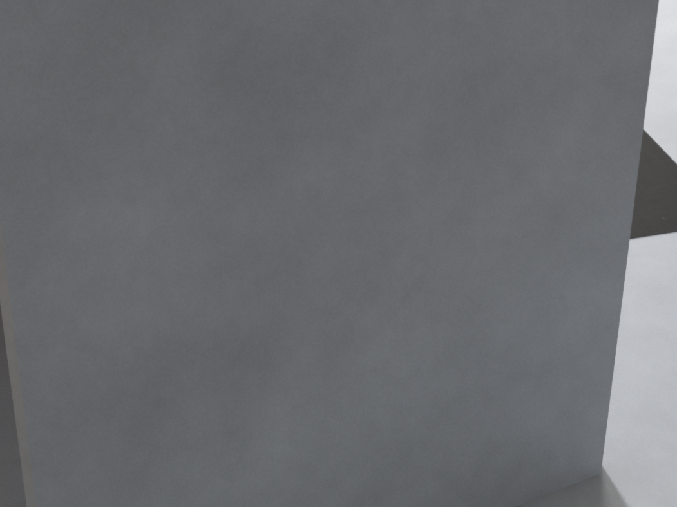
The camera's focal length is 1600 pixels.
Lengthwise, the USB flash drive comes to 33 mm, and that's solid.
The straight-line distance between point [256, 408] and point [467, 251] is 79 mm.
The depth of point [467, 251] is 479 mm.
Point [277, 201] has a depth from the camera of 434 mm.
